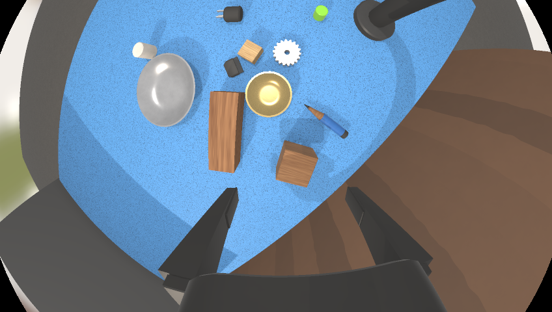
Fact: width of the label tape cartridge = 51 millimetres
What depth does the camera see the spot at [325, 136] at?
The depth is 353 millimetres.
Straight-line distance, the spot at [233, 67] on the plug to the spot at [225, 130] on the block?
That's roughly 120 millimetres.
